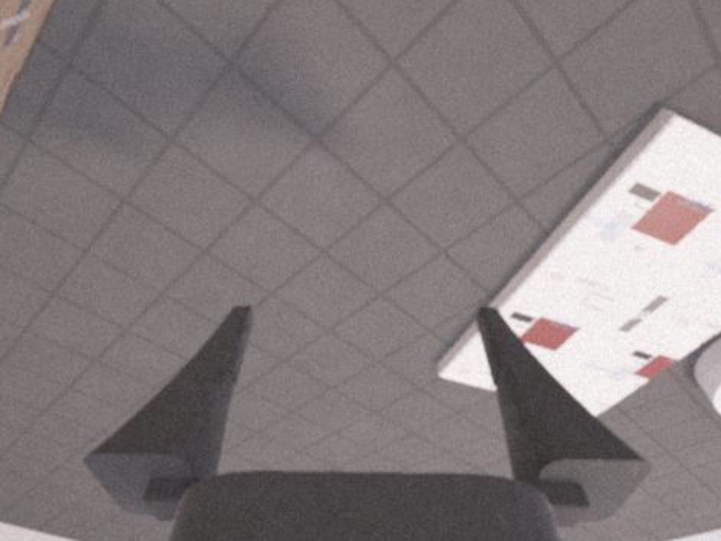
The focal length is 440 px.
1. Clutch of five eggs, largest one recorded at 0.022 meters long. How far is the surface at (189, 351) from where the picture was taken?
approximately 0.317 meters
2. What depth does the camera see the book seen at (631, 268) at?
approximately 0.252 meters
